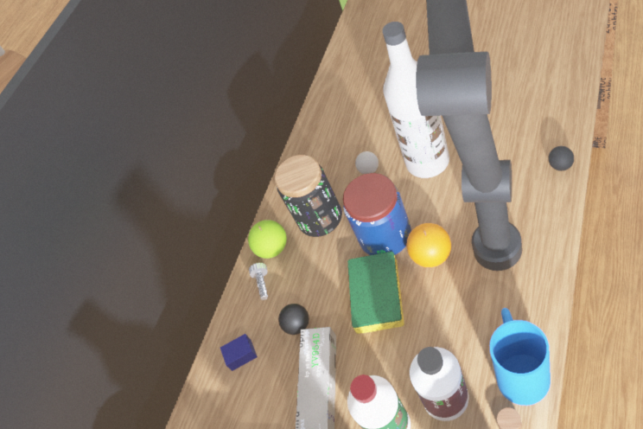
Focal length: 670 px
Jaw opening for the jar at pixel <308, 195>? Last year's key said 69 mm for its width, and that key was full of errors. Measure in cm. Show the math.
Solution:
Depth ≈ 103.9 cm
Edges: (287, 206), (329, 185)
Apparent span = √((329 − 287)² + (206 − 185)²) = 47 px
Actual span = depth × apparent span ÷ focal length = 103.9 × 47 ÷ 670 = 7.3 cm
